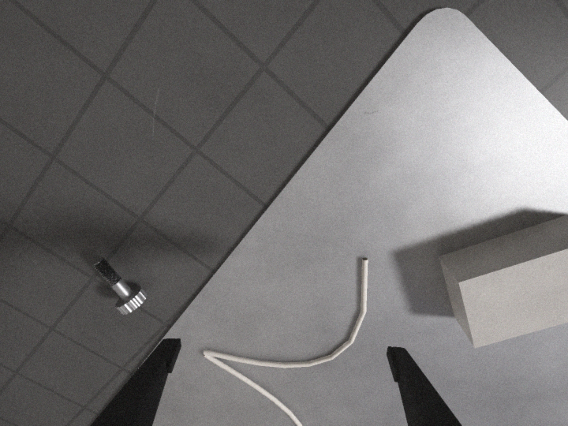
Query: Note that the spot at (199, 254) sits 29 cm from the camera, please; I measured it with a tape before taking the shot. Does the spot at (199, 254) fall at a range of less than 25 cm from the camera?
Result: No
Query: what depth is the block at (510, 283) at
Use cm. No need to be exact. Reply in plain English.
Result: The camera is 25 cm from the block at (510, 283).
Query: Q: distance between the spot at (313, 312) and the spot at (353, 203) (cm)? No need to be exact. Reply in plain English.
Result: I get 11 cm.
